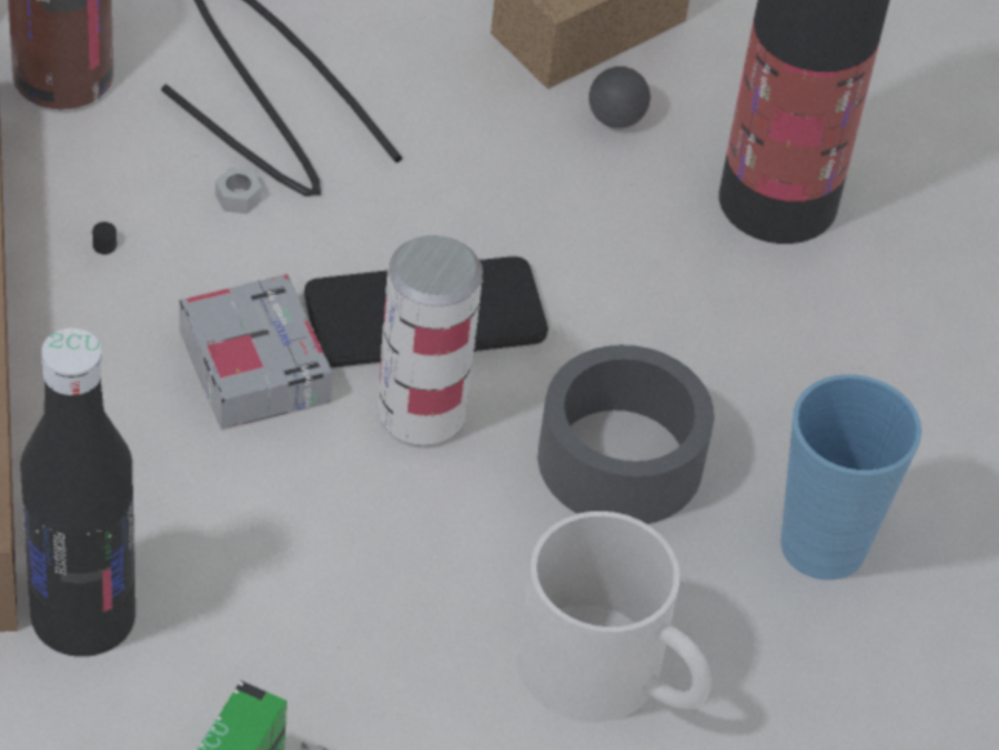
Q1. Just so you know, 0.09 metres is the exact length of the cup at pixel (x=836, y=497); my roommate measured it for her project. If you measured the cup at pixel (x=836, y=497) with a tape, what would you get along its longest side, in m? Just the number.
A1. 0.09

